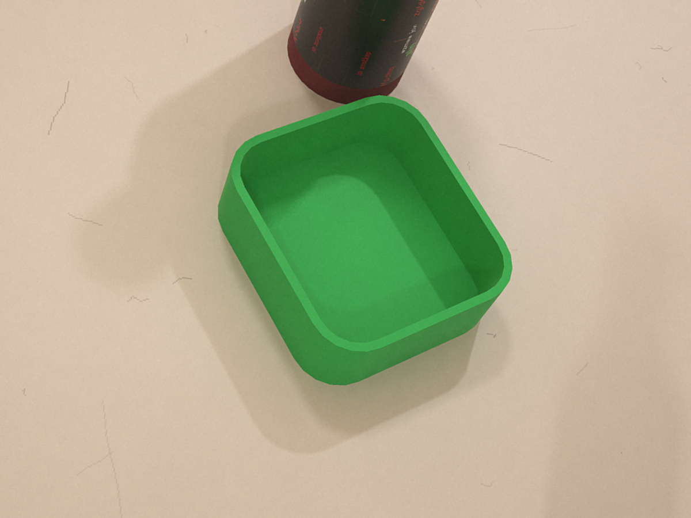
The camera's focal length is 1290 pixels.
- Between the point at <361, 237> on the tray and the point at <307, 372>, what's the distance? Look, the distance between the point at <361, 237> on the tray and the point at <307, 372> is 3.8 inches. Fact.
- I get 3.8 inches.
